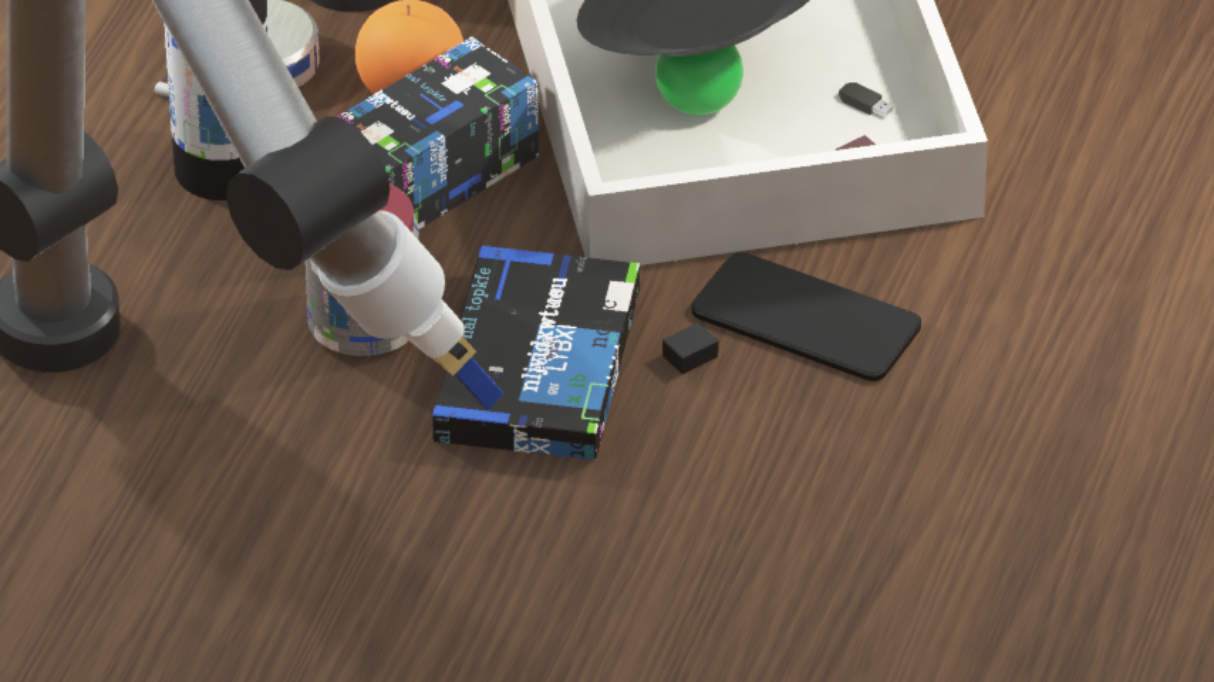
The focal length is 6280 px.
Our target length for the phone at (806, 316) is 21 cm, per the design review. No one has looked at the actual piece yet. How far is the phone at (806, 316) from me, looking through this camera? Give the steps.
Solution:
Real size: about 15.8 cm
Edge pixels: (709, 281), (903, 350)
Size in the image = sqrt((903 - 709)^2 + (350 - 281)^2) = 206 px
Depth = focal length * real size / size in the image = 6280 * 15.8 / 206 = 481.7 cm
